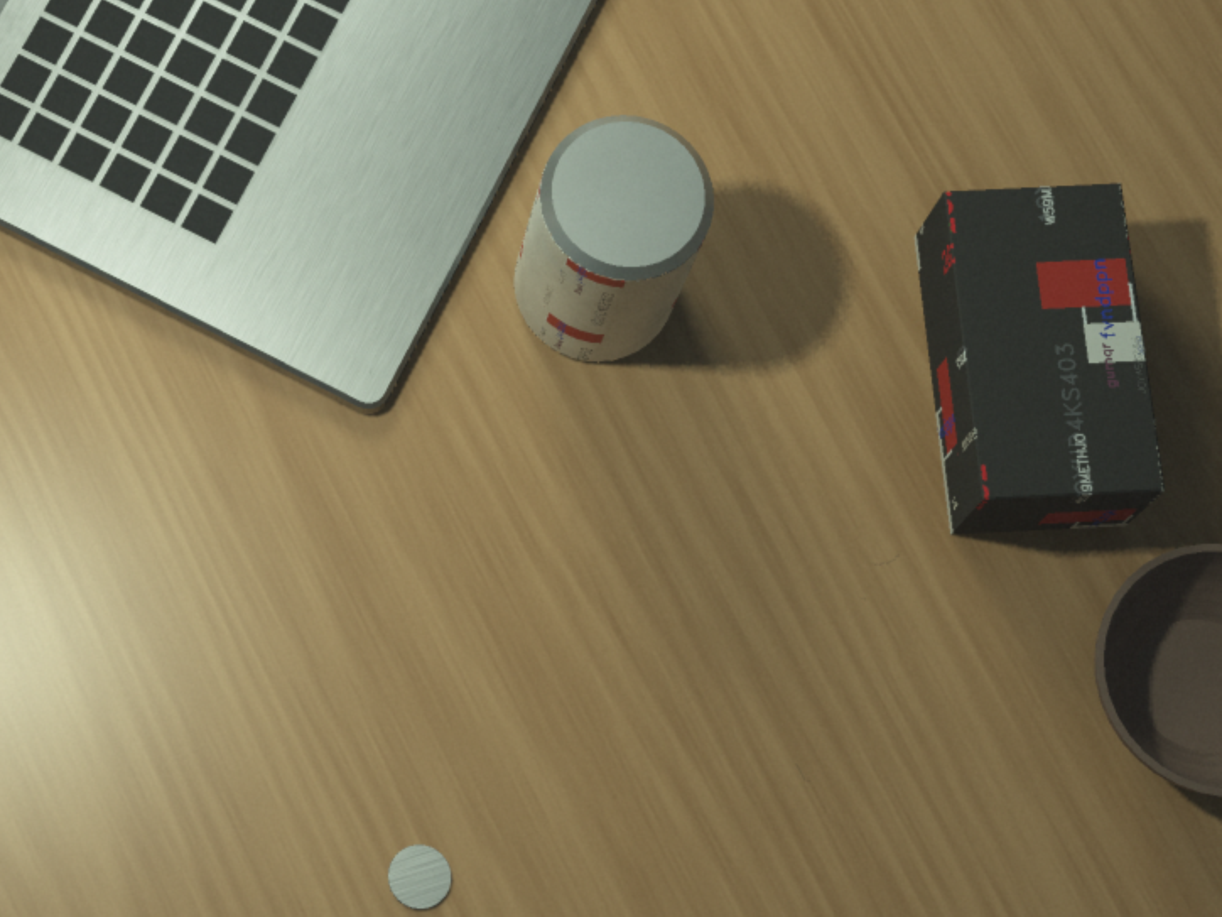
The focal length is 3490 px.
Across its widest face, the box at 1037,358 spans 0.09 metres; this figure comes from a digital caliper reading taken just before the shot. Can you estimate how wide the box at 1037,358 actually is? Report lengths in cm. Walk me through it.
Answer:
True size ≈ 9.0 cm (given)
Answer: 9.0 cm
